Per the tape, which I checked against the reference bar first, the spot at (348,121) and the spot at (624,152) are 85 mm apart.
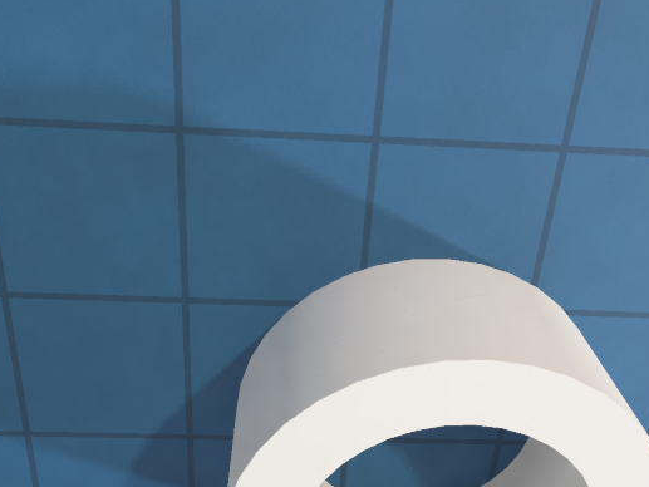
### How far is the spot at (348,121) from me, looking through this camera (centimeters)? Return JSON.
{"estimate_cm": 20.6}

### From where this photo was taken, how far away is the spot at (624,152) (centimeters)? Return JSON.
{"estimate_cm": 21.4}

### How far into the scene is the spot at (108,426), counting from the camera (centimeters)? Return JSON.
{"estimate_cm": 25.2}

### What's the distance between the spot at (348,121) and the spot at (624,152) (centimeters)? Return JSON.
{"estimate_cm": 8.5}

